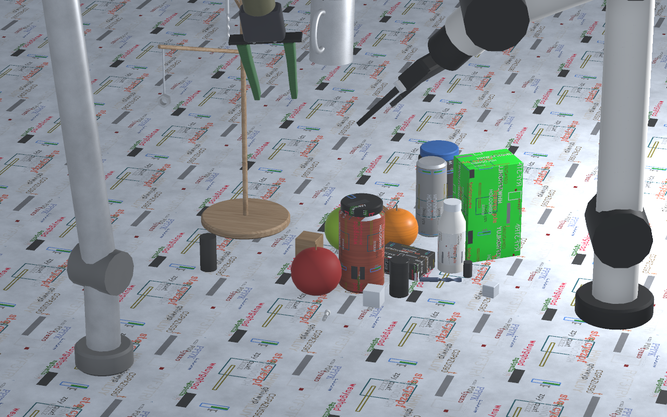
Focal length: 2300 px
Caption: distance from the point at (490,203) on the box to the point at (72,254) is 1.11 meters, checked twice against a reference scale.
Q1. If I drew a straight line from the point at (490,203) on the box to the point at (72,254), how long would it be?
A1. 1.11 meters

